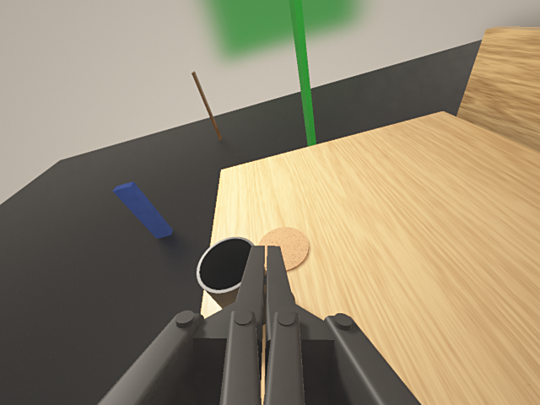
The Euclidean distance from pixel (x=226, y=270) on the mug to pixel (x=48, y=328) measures 80.2 inches.
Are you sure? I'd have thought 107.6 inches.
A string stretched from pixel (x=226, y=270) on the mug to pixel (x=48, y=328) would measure 80.2 inches.
